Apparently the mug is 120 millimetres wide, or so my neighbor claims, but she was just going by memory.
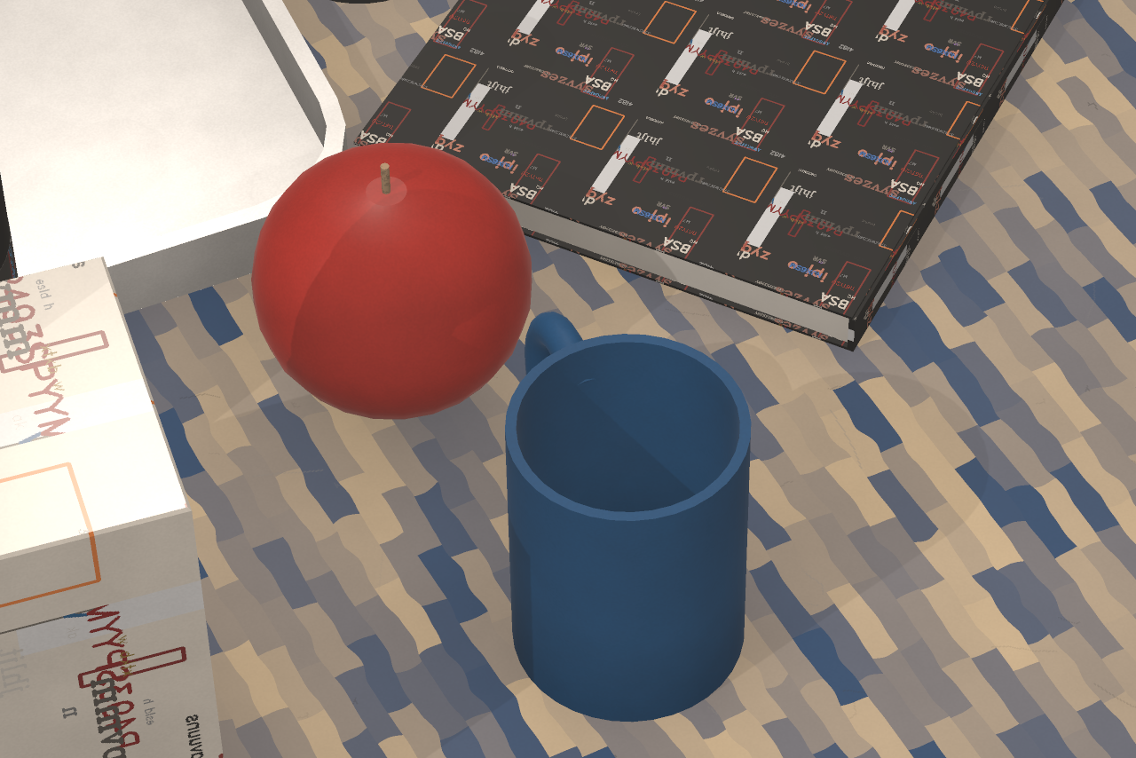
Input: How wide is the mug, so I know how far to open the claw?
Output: 65 millimetres
